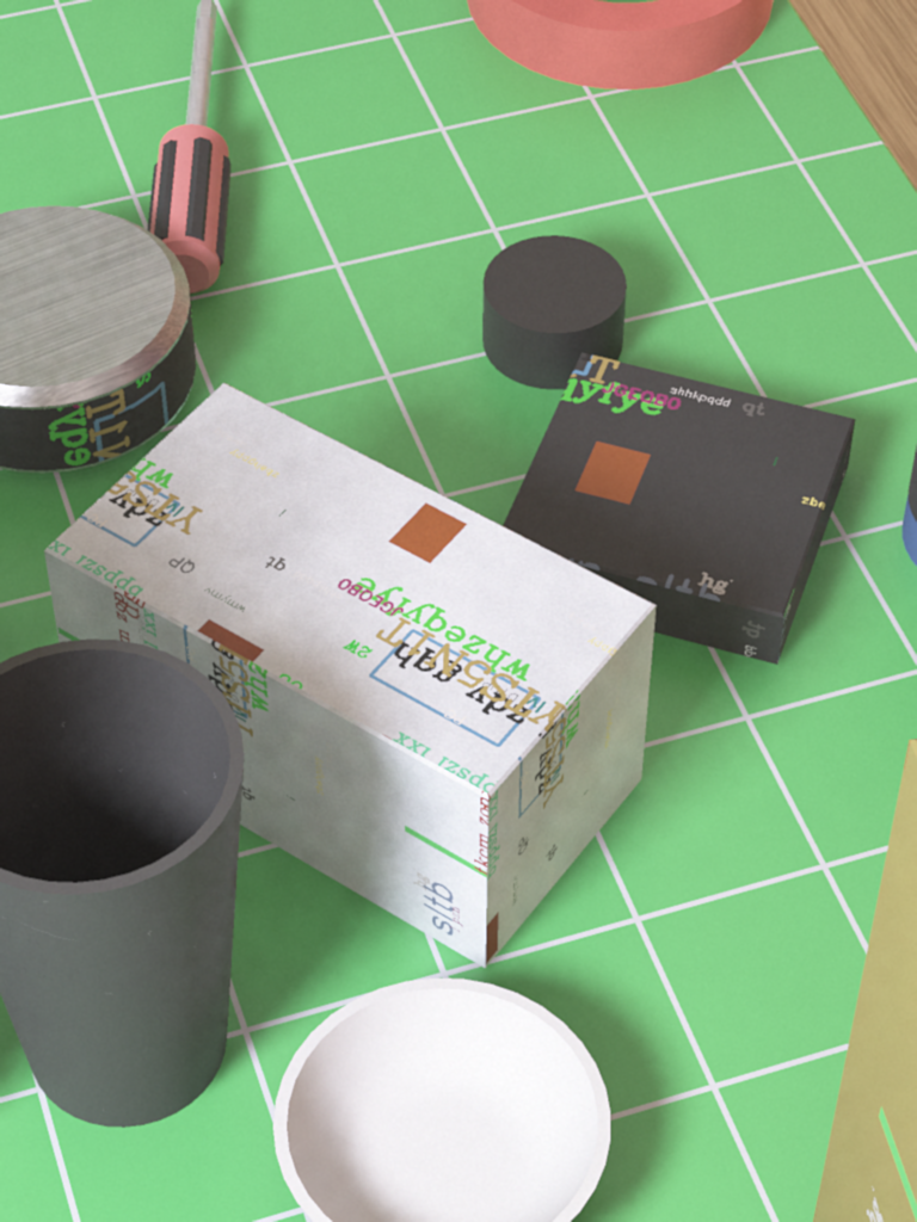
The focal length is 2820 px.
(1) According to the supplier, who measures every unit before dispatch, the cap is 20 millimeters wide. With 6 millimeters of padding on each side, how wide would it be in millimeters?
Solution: 32
